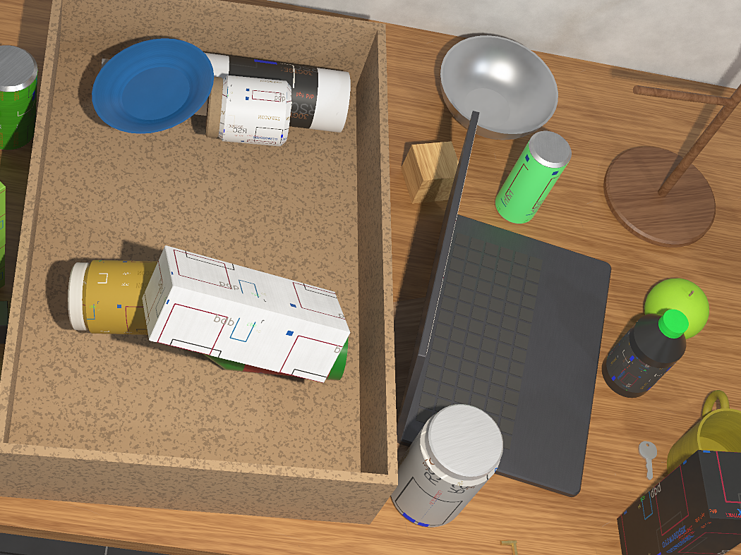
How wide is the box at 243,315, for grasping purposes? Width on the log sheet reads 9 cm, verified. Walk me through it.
Real span ≈ 9.0 cm (your figure)
No estimate is needed, so the answer is 9.0 cm.
